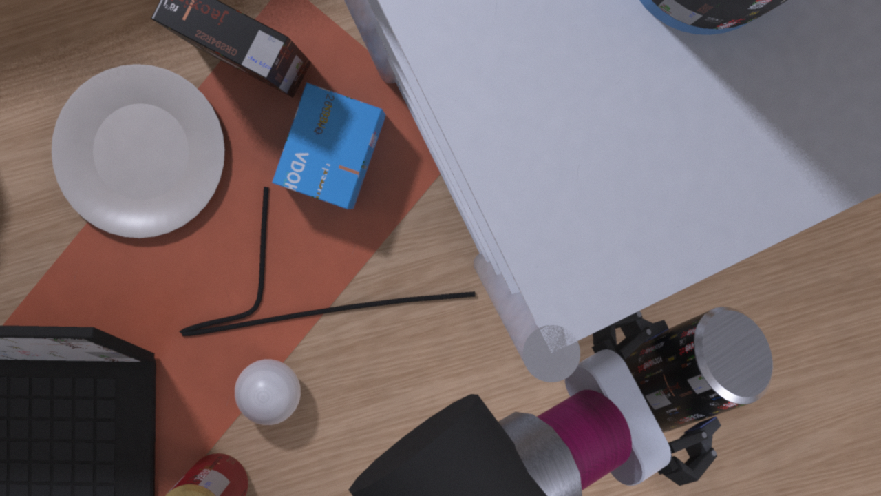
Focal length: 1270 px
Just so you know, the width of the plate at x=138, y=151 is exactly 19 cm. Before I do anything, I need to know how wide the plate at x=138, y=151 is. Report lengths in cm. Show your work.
Actual size ≈ 19.0 cm (your figure)
Answer: 19.0 cm
